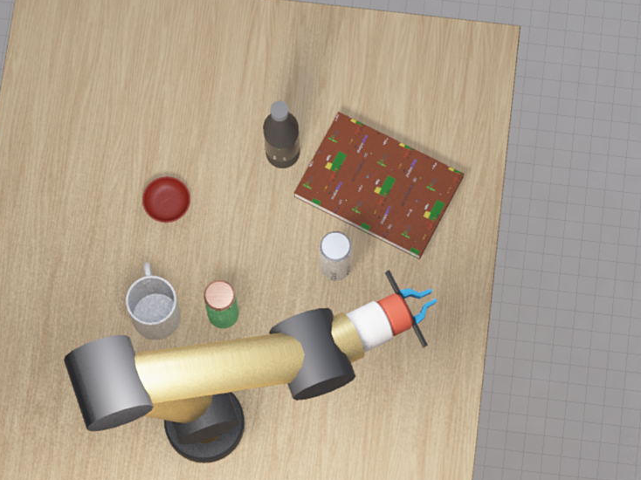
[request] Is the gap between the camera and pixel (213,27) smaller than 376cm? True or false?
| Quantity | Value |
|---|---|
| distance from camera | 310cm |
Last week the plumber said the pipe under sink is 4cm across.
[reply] True
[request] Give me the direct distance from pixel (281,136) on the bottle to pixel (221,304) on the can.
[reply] 22cm
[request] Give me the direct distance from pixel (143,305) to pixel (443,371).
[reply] 39cm
